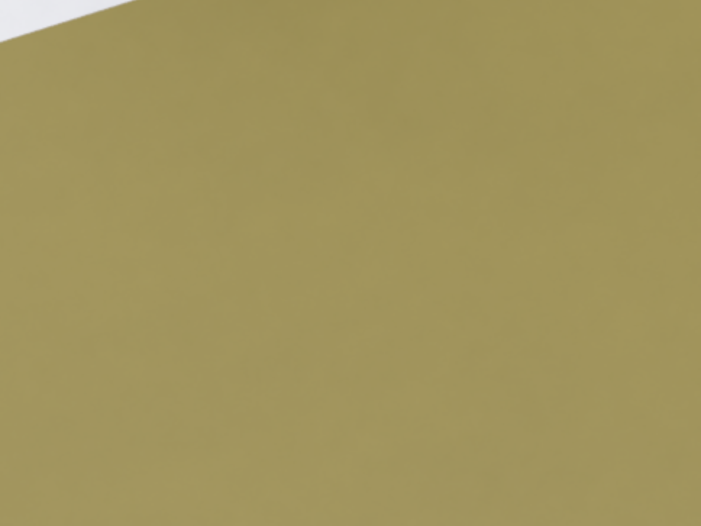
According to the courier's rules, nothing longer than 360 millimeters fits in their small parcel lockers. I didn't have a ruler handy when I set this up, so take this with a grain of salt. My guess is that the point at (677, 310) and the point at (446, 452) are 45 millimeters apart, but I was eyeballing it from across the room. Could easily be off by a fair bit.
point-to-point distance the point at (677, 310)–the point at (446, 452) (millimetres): 40
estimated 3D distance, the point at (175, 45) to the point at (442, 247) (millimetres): 71
